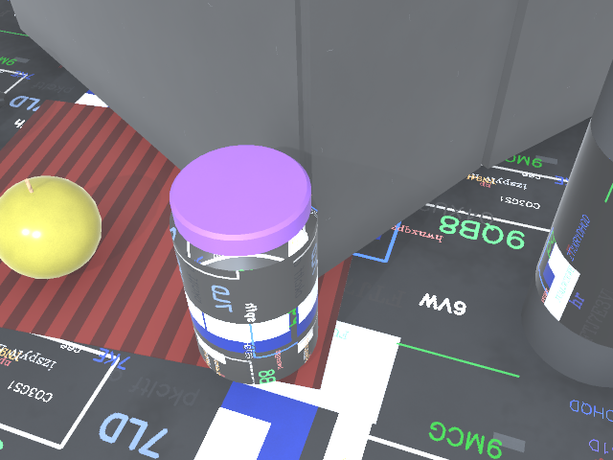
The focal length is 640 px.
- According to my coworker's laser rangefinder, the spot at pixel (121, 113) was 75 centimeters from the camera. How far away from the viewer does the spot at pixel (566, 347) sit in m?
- 0.486 m.
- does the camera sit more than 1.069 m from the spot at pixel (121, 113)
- Nope.
